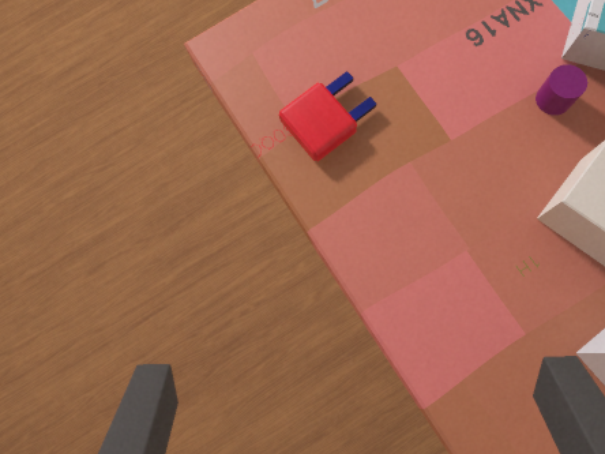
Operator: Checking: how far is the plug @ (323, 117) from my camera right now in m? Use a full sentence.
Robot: Measured from the camera, the plug @ (323, 117) is 0.318 m away.
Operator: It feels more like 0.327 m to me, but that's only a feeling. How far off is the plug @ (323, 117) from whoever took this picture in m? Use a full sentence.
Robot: The distance from the camera to the plug @ (323, 117) is 0.318 m.
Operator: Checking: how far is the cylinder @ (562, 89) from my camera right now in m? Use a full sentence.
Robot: Measured from the camera, the cylinder @ (562, 89) is 0.304 m away.
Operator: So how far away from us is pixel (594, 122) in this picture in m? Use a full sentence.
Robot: In camera coordinates, pixel (594, 122) has a depth of 0.321 m.
